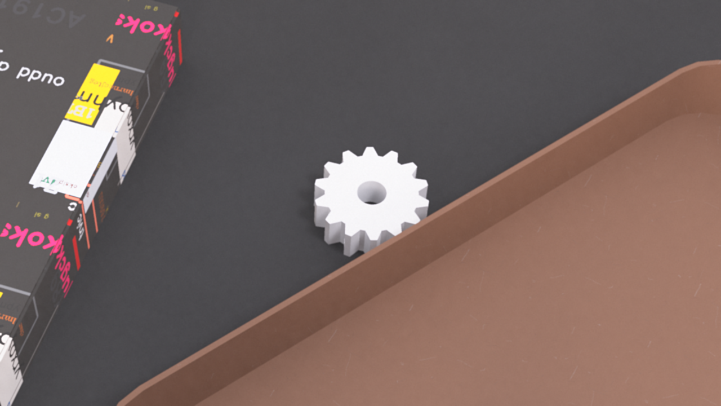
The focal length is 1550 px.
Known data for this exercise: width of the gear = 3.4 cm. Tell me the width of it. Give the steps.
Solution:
True span ≈ 3.4 cm, as given
There's nothing to calculate: the width is 3.4 cm.
